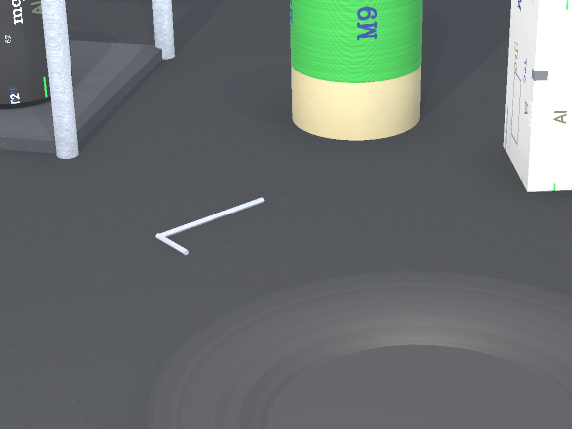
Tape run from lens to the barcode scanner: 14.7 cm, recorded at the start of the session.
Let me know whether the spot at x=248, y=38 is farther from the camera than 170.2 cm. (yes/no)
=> No
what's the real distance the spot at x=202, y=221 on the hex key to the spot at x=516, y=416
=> It comes to 25.5 cm.
